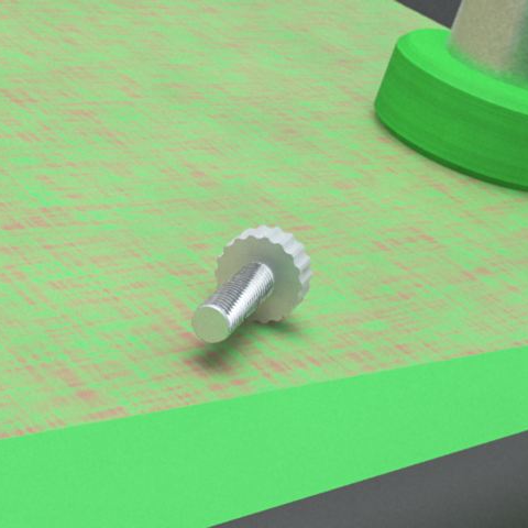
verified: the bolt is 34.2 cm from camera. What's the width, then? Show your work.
Distance from the camera = 34.2 cm (given)
Edge pixels: (218, 258), (279, 319)
Apparent size = √((279 - 218)² + (319 - 258)²) = 86 px
Focal length ≈ 1290 px
Physical size = distance from the camera × apparent size / focal length = 34.2 × 86 / 1290 = 2.3 cm
